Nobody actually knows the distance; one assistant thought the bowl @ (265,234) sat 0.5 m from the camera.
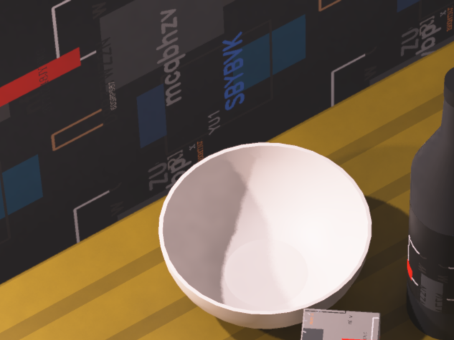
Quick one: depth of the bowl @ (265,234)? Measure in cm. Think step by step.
True size ≈ 17.5 cm
Edge pixels: (159, 235), (370, 235)
Apparent size = 370 − 159 = 211 px
Focal length ≈ 3170 px
Depth = focal length × true size / apparent size = 3170 × 17.5 / 211 = 262.9 cm
